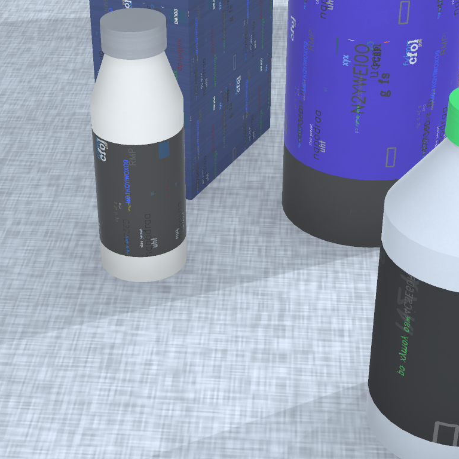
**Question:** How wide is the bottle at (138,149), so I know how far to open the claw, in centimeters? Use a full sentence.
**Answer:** The width of the bottle at (138,149) is 4.3 cm.

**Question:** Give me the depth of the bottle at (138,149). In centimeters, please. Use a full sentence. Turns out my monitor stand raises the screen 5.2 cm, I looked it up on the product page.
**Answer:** The bottle at (138,149) has a depth from the camera of 49.9 cm.

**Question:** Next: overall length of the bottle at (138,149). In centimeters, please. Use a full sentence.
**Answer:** The true length of the bottle at (138,149), not its pixel size, is 13.4 cm.

